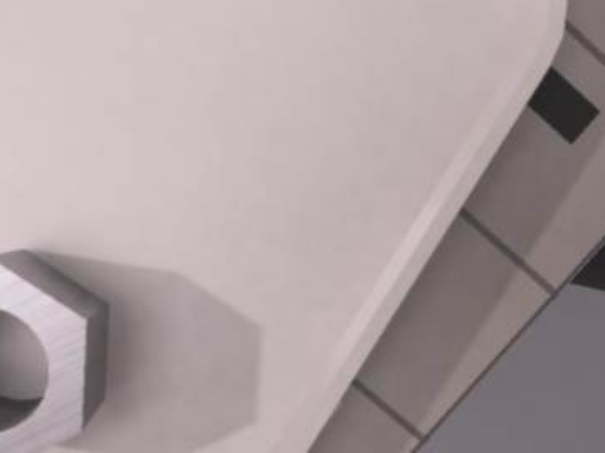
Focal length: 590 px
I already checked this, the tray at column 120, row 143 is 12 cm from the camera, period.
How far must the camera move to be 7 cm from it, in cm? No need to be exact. 5 cm
